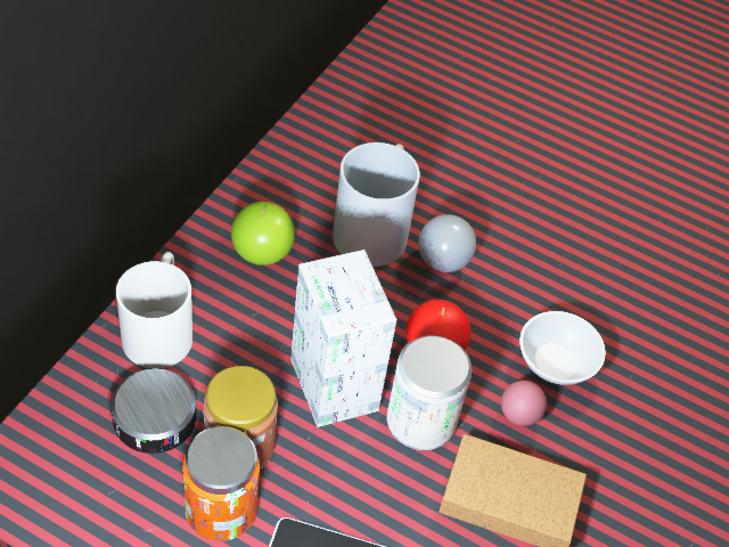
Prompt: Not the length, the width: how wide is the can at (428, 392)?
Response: about 0.071 m

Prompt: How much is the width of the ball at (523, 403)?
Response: about 0.046 m

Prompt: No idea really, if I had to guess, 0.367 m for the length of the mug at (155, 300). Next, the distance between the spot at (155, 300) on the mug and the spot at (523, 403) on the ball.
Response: about 0.412 m

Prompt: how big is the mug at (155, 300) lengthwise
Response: about 0.112 m

